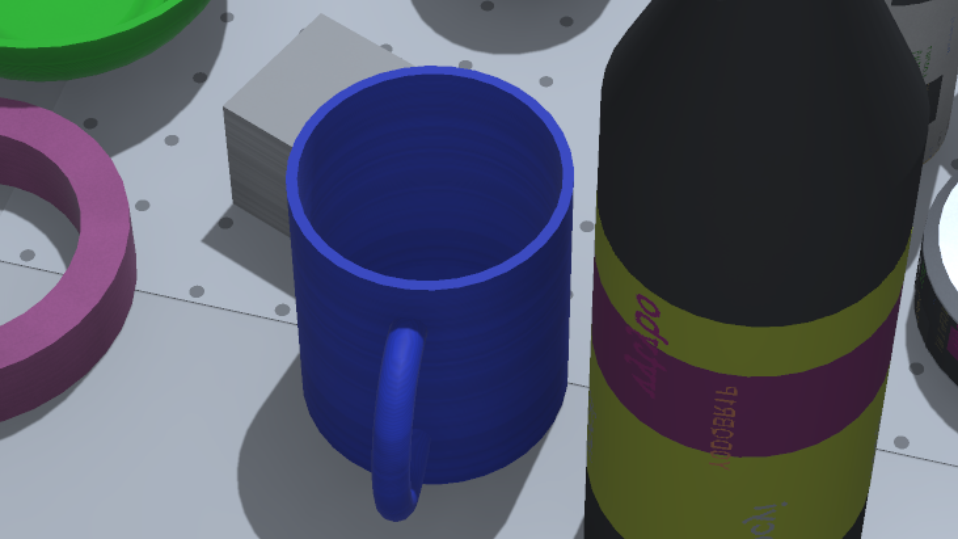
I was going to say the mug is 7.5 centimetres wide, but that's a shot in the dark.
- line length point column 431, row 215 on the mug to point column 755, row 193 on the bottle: 22.2 centimetres
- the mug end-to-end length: 11.7 centimetres
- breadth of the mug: 7.4 centimetres
